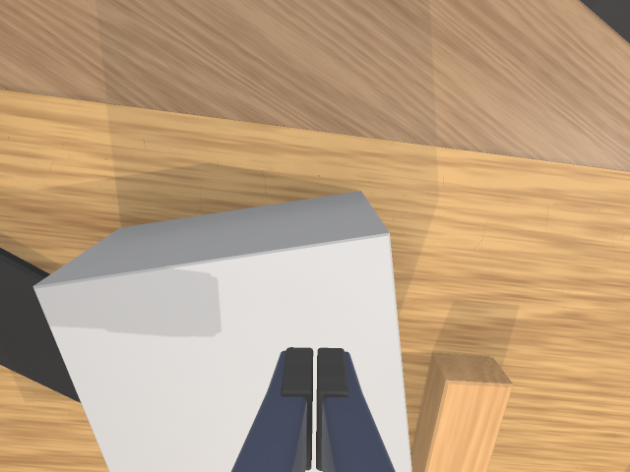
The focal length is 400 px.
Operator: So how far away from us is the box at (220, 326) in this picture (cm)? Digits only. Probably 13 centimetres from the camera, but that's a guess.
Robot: 16
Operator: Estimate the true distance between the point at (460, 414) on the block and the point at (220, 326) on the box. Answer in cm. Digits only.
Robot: 16
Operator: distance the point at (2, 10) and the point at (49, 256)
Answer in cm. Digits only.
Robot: 13
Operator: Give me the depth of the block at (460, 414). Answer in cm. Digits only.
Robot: 24
